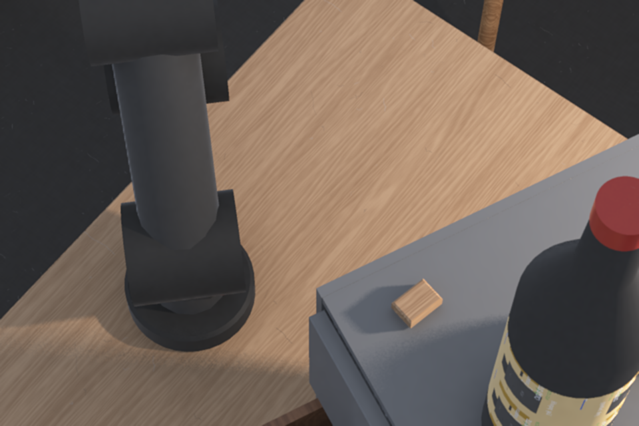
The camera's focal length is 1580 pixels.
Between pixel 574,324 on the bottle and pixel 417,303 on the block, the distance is 0.24 m.
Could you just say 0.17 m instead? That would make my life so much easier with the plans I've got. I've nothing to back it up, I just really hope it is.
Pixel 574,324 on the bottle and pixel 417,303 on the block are 0.24 m apart.
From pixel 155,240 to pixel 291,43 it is 0.38 m.
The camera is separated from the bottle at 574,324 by 0.78 m.
